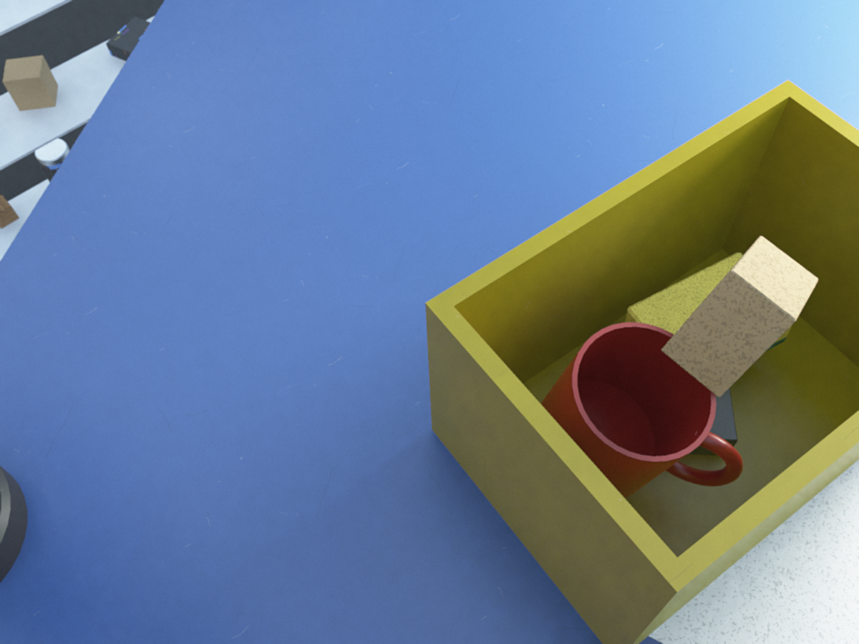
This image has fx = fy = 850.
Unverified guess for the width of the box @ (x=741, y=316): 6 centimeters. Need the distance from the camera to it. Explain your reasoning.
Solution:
Real size ≈ 4.3 cm
Endpoints: (712, 290), (773, 343)
Apparent size = sqrt((773 - 712)^2 + (343 - 290)^2) = 81 px
Distance = focal length * real size / apparent size = 850 * 4.3 / 81 = 45.1 cm
